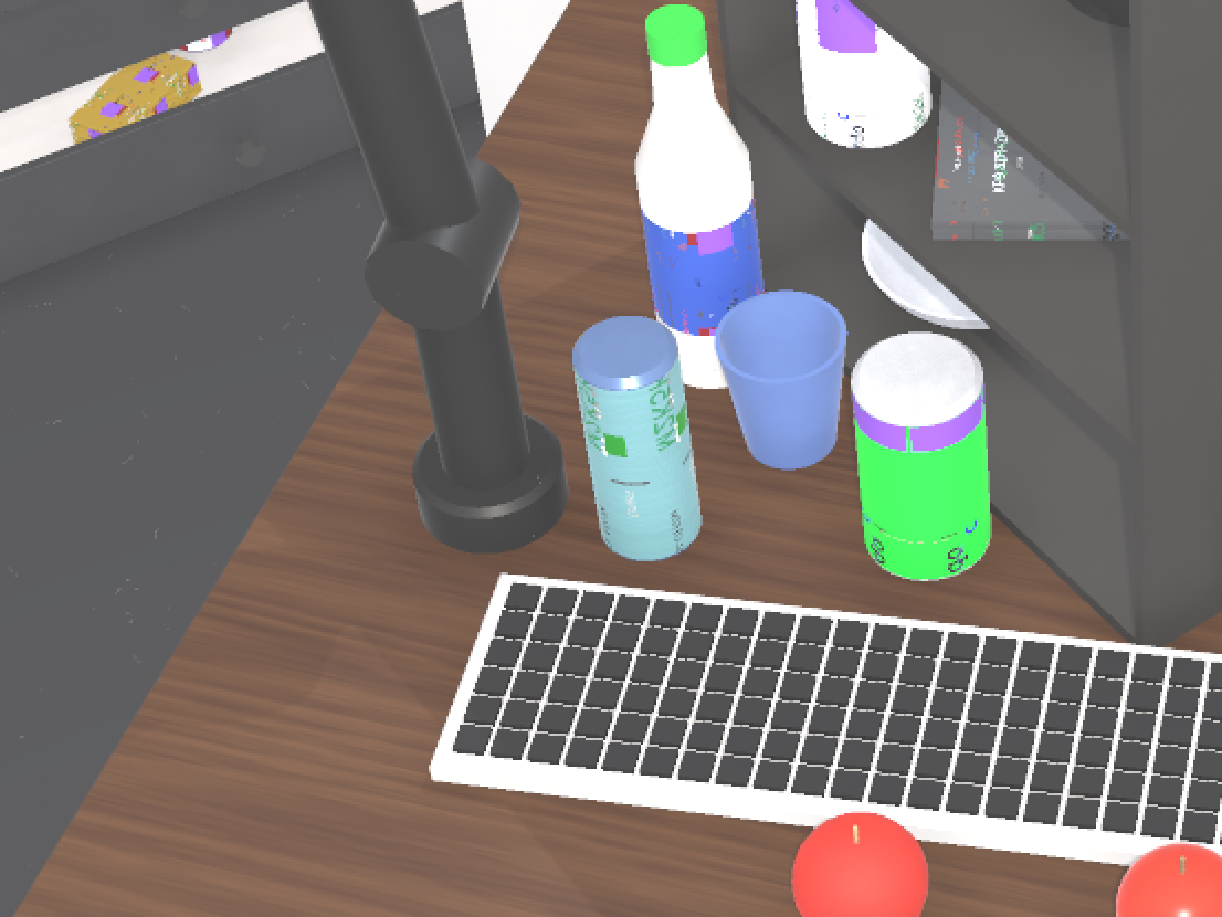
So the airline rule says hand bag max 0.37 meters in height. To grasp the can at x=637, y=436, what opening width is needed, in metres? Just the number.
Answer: 0.05
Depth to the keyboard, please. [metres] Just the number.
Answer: 1.74
